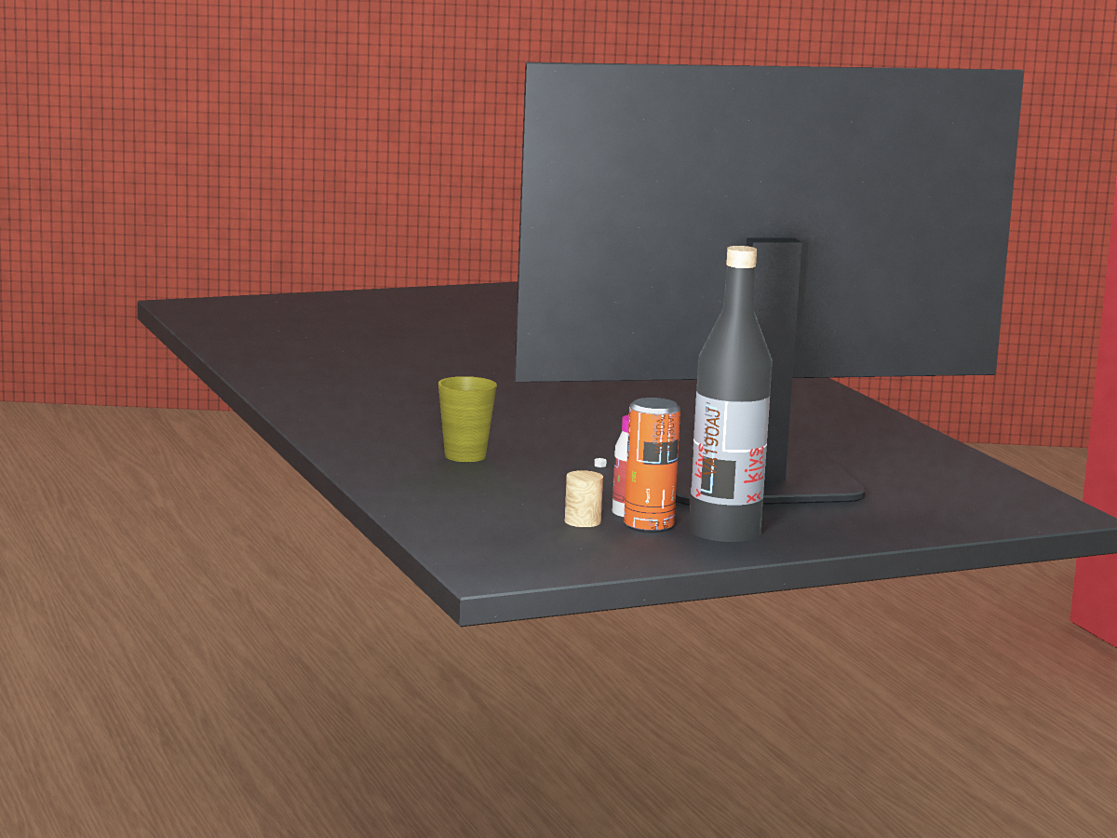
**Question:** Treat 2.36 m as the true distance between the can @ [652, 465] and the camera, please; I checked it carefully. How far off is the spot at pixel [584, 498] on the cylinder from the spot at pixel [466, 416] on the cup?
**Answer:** 0.25 m

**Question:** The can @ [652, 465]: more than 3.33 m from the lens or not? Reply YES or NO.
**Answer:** NO

